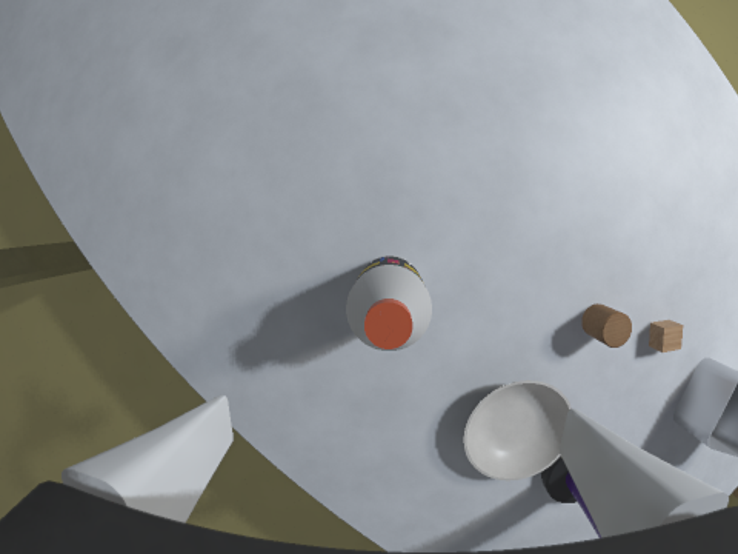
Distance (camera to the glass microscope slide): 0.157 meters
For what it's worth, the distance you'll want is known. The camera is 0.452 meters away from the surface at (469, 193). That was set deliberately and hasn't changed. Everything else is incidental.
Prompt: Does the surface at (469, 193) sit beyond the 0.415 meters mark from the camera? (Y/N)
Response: Y

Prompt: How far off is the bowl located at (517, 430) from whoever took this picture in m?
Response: 0.481

